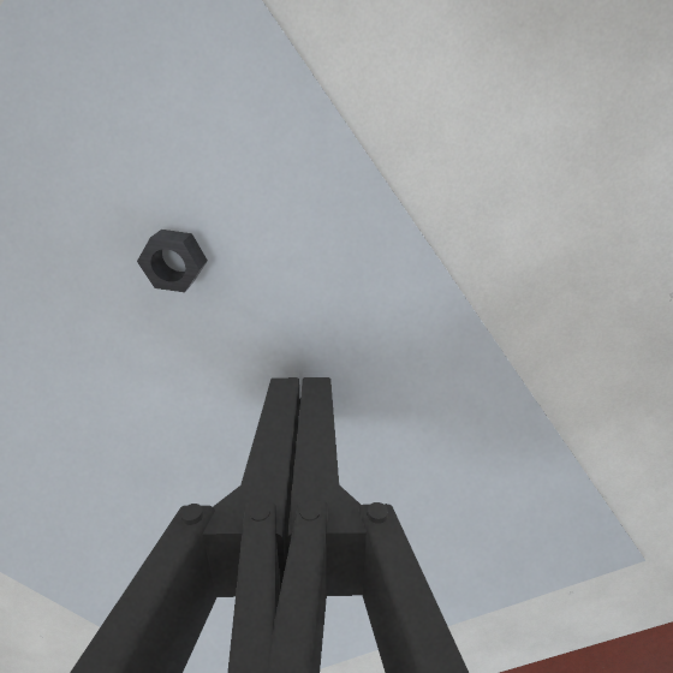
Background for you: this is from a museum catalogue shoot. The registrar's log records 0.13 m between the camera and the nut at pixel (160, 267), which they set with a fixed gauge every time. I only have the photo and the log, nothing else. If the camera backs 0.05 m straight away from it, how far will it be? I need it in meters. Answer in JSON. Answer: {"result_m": 0.18}
